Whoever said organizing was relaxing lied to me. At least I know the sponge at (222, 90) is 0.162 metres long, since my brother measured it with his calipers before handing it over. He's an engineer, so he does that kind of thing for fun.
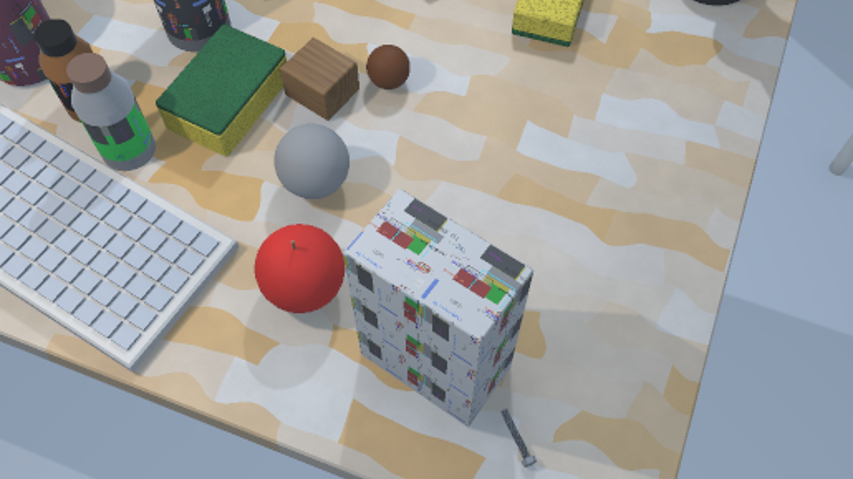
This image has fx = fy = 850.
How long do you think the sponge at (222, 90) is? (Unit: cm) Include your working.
Real size = 16.2 cm (from the question)
Answer: 16.2 cm
